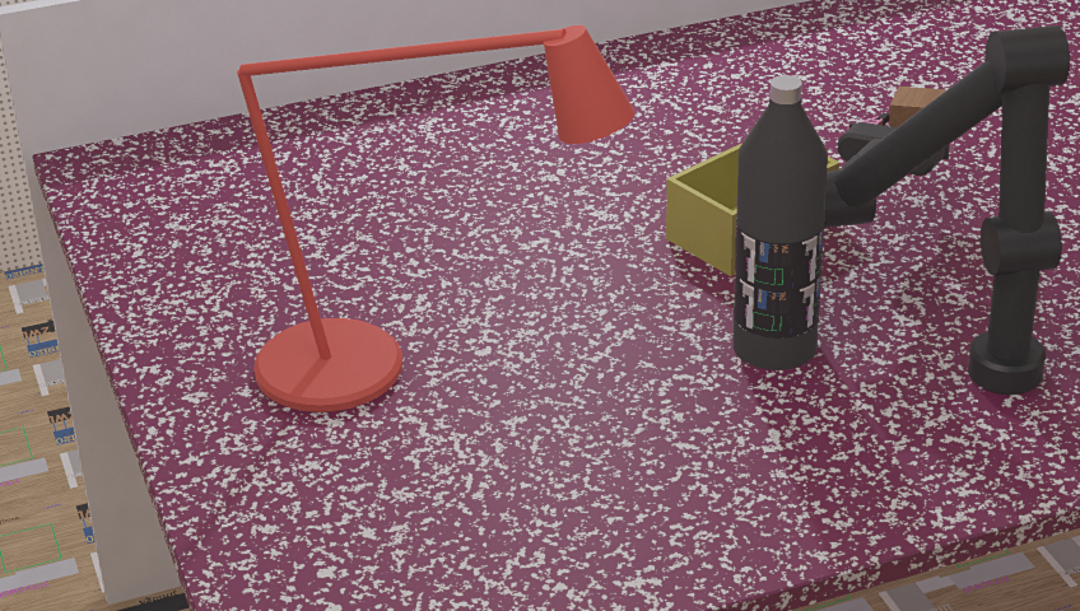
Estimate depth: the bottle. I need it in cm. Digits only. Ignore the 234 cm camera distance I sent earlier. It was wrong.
211
